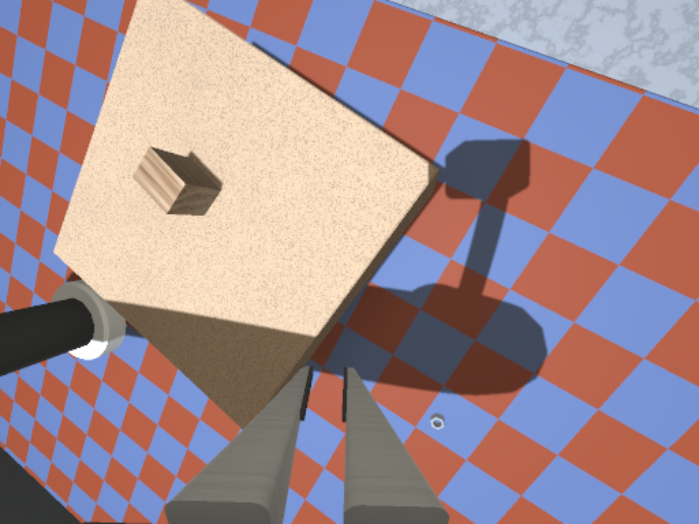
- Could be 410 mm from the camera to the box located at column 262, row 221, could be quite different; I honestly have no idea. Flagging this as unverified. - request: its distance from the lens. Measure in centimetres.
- Roughly 13.9cm
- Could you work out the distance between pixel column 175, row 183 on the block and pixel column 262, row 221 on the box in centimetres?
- Roughly 4.1cm
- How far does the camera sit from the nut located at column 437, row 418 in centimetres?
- Roughly 21.5cm
